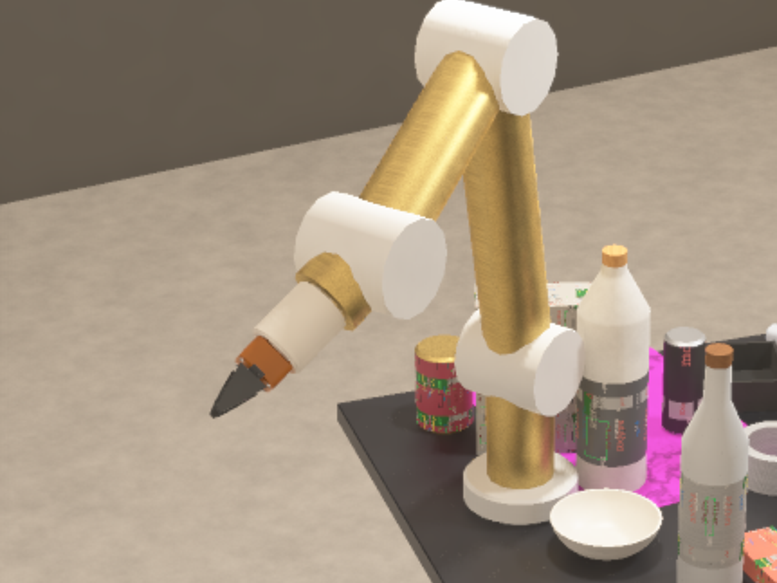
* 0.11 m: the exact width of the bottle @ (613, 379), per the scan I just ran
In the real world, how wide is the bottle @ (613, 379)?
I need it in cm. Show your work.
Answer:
Physical size = 11.0 cm (given)
Answer: 11.0 cm
